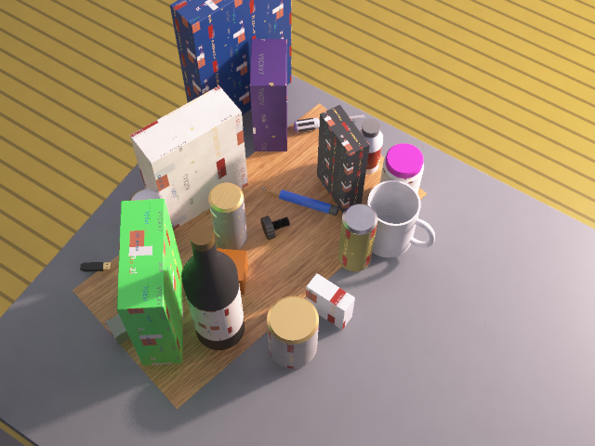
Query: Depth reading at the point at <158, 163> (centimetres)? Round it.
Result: Roughly 119 centimetres.
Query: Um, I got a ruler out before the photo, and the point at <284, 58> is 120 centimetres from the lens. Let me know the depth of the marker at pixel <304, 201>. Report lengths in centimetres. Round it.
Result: The camera is 126 centimetres from the marker at pixel <304, 201>.
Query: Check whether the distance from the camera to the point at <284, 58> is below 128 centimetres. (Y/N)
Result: Y
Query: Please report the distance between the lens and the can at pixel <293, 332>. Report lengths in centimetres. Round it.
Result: The depth is 106 centimetres.
